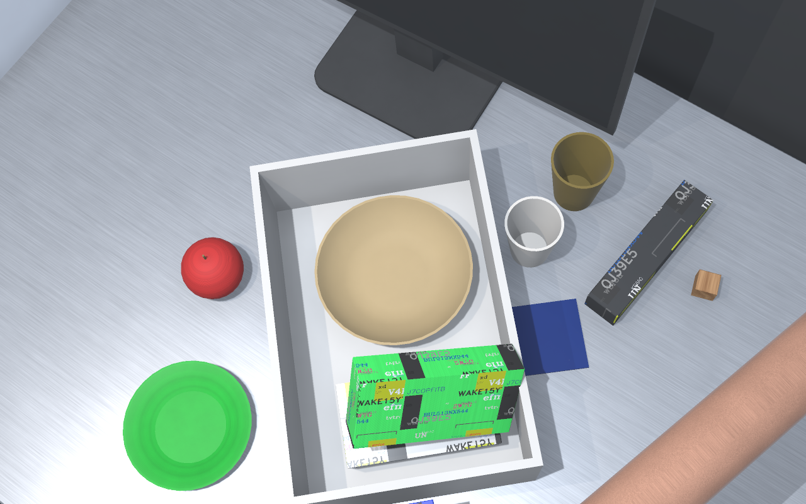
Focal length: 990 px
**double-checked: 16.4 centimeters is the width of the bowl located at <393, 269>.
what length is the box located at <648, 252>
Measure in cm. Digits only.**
17

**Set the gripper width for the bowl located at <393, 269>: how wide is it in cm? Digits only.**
16.4

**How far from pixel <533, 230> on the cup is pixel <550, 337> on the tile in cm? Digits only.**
11.8

